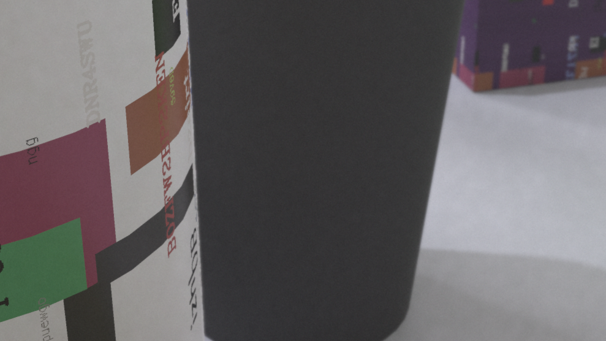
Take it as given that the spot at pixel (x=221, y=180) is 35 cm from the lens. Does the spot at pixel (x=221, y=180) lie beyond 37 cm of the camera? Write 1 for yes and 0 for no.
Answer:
0
